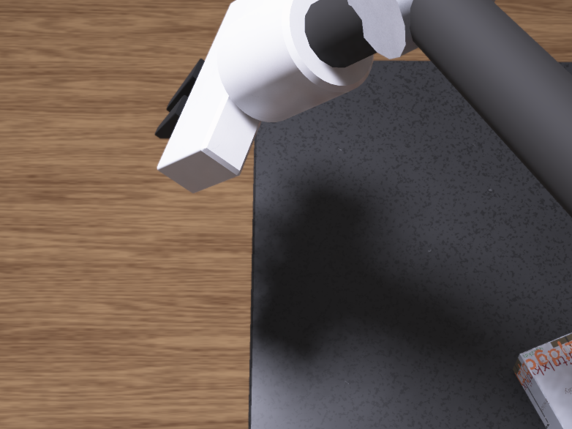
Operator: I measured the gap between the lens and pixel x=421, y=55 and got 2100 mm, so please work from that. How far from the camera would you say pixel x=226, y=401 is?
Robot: 1709 mm
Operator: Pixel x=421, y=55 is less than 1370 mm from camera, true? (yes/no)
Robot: no
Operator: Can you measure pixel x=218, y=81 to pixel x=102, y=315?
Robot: 1210 mm
